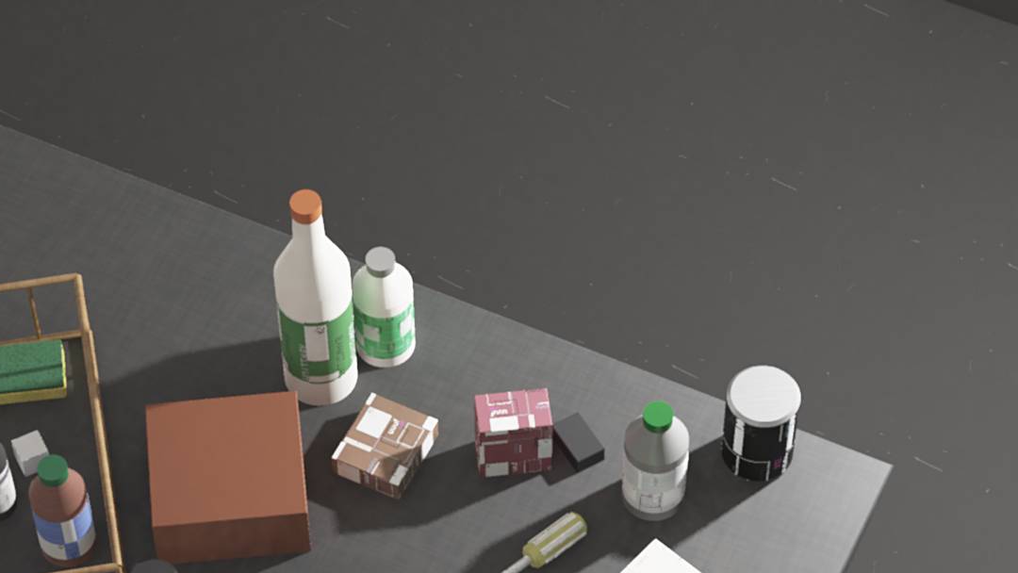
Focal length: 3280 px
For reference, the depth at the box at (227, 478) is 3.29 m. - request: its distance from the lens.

The stated value is 3.29 m.

